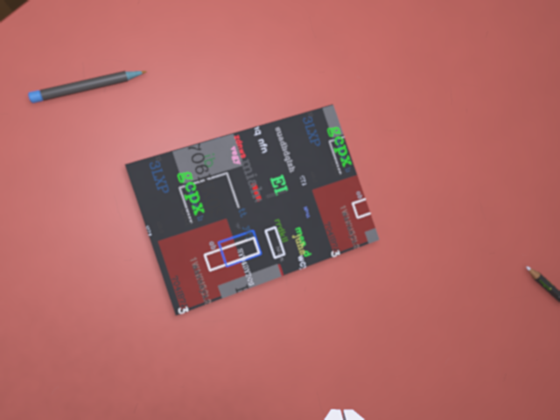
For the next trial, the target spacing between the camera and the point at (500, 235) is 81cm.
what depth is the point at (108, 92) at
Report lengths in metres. Close to 0.406 m.
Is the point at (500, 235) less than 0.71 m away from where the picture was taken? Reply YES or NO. YES
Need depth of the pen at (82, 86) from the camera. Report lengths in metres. Estimated at 0.393 m.
